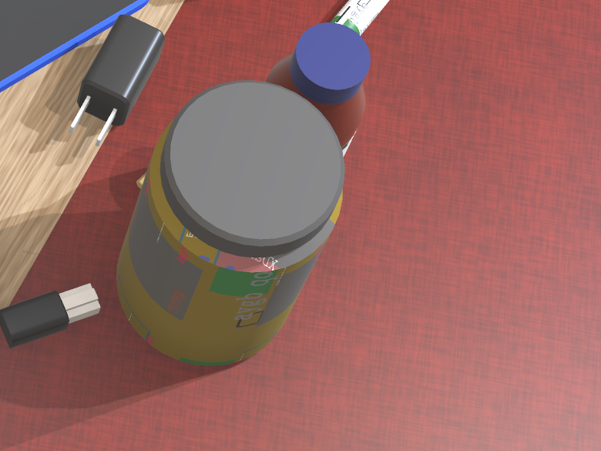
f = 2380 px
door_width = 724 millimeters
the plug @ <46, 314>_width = 17 millimeters.
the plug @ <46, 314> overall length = 42 millimeters.
